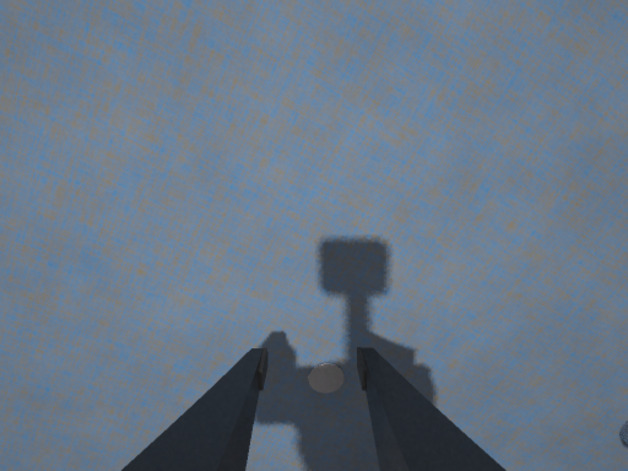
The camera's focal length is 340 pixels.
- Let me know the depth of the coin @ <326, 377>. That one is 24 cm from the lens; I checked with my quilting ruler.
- 24 cm
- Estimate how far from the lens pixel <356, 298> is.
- approx. 22.3 cm
